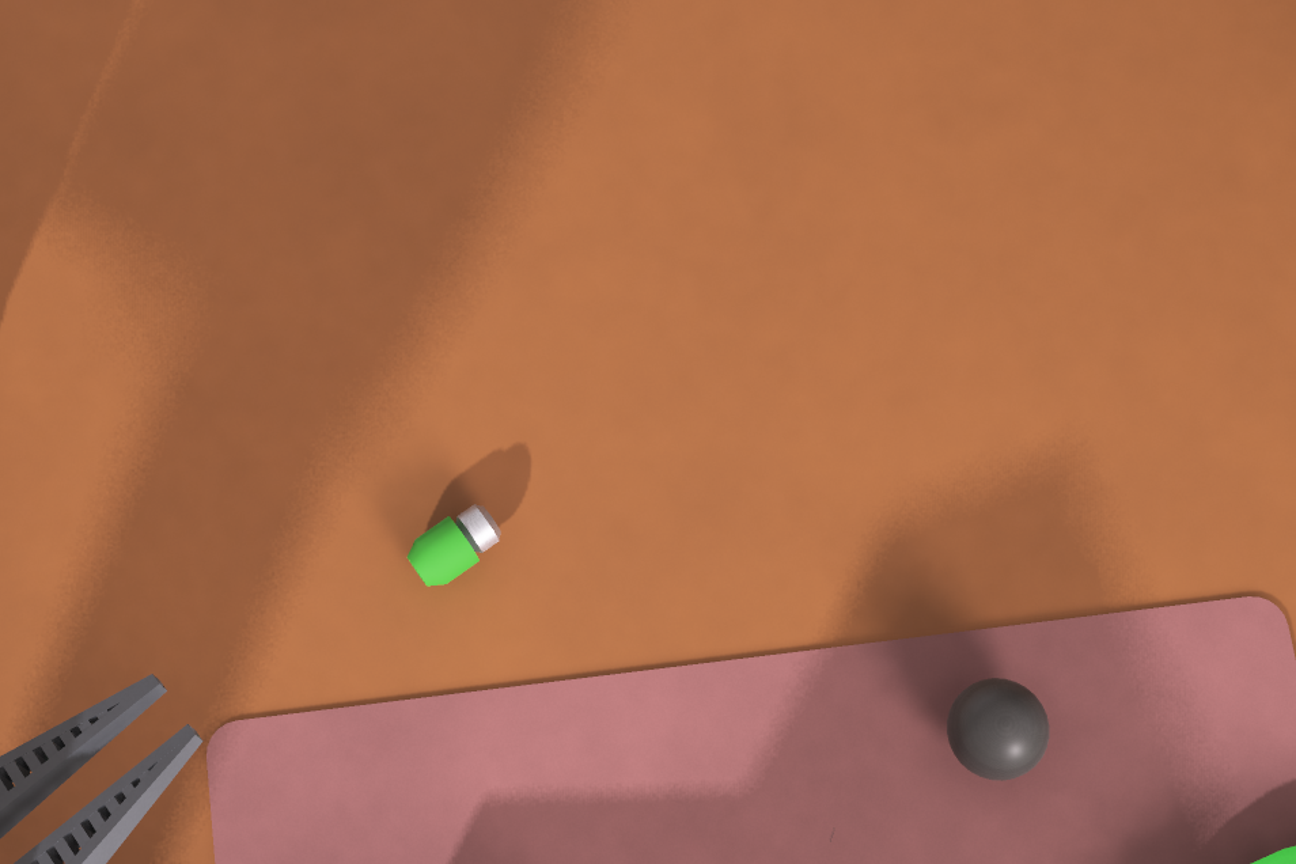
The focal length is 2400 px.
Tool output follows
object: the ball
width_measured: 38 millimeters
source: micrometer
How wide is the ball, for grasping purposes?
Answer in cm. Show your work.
Physical size = 3.8 cm (from the question)
So the width is 3.8 cm.
